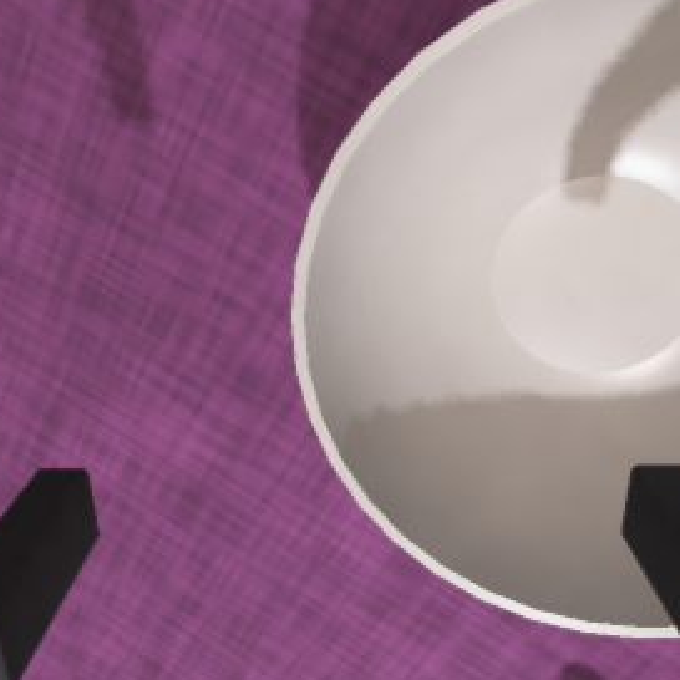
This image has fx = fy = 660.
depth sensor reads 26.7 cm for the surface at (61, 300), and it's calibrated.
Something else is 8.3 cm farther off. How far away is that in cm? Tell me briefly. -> It works out to 35 cm.
